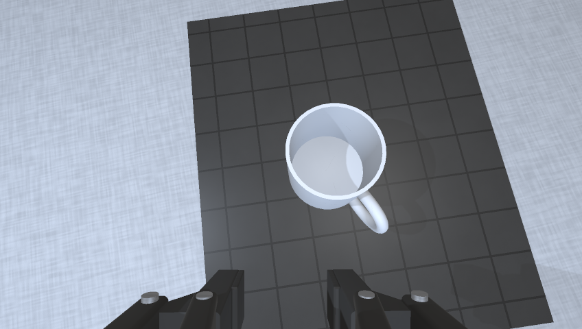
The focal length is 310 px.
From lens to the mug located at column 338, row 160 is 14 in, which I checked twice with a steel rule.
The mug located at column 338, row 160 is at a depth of 14 in.
